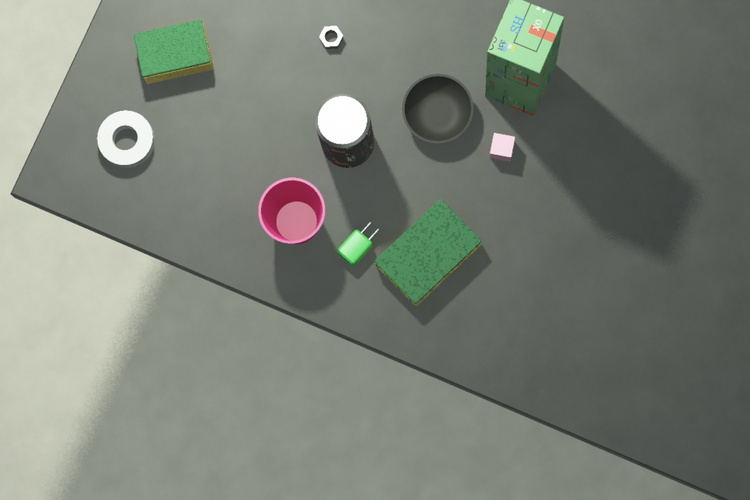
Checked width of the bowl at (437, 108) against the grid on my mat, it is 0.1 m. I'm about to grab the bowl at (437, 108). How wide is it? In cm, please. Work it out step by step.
Real span ≈ 10.0 cm (from the question)
No estimate is needed, so the answer is 10.0 cm.
